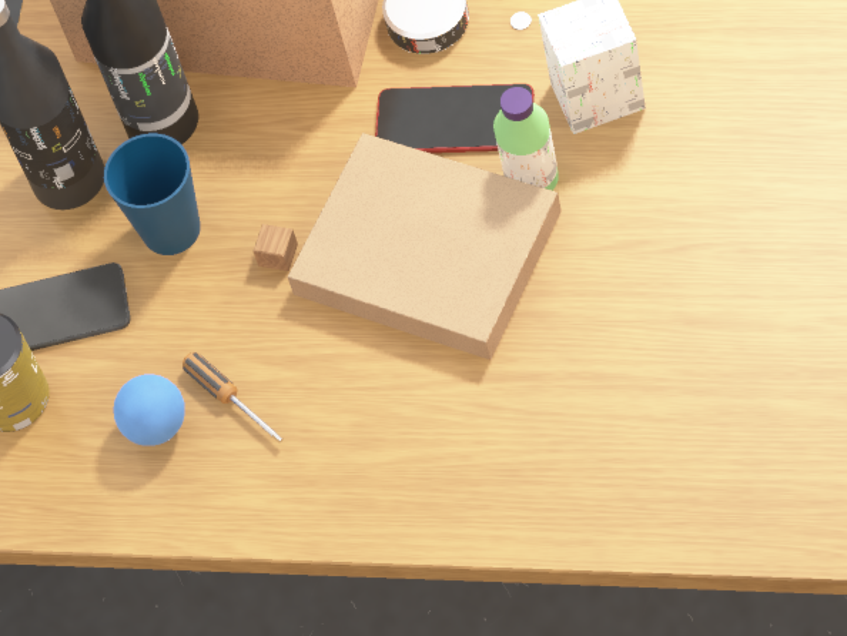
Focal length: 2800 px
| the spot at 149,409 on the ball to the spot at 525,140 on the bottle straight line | 0.43m |
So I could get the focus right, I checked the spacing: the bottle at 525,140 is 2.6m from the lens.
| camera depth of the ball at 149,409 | 2.55m |
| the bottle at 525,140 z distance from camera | 2.6m |
